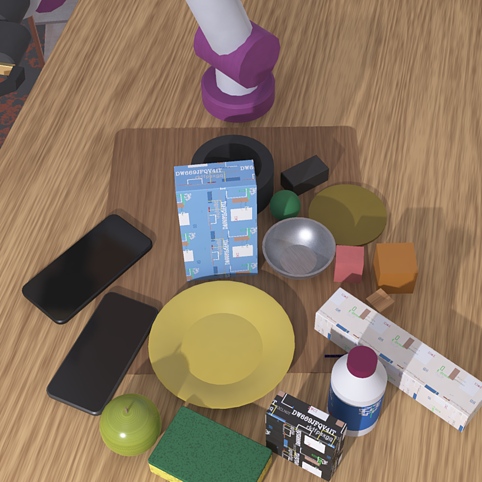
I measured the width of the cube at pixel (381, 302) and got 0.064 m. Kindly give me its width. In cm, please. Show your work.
Real size ≈ 6.4 cm (your figure)
Answer: 6.4 cm
